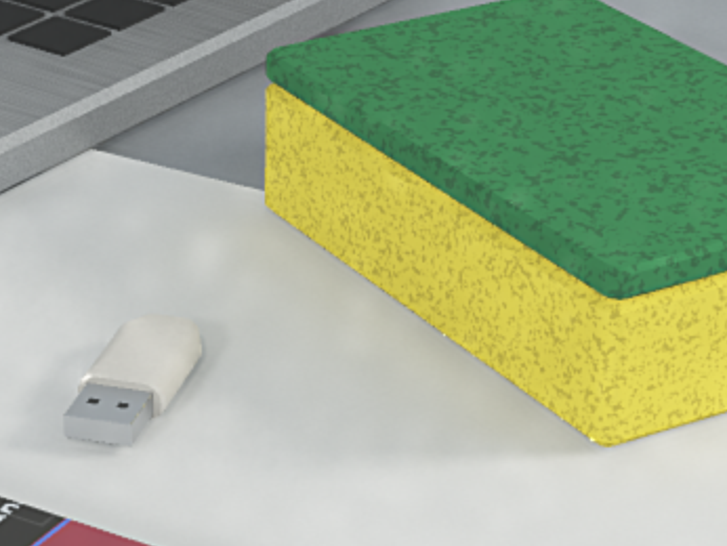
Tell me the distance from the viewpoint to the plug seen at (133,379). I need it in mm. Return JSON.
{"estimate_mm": 474}
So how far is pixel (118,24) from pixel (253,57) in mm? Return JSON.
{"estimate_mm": 31}
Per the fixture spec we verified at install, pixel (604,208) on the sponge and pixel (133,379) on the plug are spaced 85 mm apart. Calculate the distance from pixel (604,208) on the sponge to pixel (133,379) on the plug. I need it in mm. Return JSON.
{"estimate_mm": 85}
